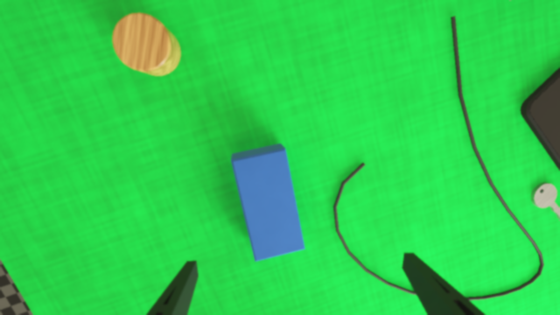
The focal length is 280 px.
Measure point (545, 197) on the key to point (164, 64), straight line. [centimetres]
Approximately 33.7 centimeters.
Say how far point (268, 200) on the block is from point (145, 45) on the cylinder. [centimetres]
About 12.5 centimeters.
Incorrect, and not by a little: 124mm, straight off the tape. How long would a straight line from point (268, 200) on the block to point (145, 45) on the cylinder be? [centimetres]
Straight line: 12.4 centimeters.
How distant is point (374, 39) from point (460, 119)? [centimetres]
It comes to 10 centimeters.
